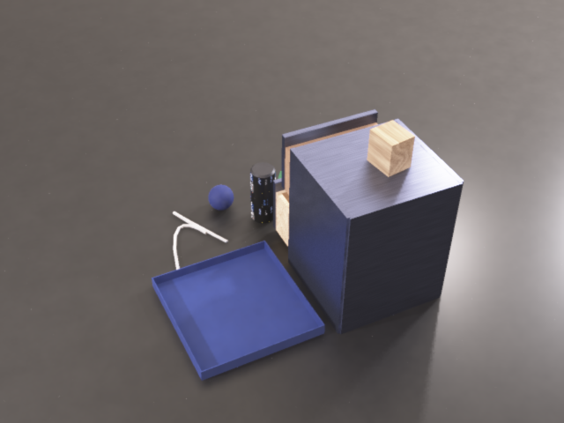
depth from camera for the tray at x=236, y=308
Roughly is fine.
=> about 155cm
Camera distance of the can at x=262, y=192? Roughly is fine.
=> about 168cm
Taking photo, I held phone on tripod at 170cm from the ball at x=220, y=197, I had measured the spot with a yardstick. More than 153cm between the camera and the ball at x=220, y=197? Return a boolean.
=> true
